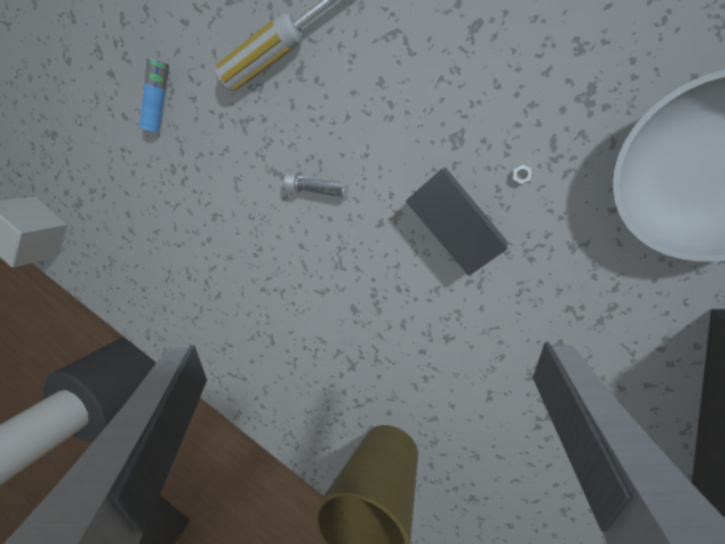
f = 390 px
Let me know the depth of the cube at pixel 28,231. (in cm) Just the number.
34.2
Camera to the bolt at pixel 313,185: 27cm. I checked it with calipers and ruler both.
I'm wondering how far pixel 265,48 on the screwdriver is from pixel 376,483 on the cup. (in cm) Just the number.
29.1
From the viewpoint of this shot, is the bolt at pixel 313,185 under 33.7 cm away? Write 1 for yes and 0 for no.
1
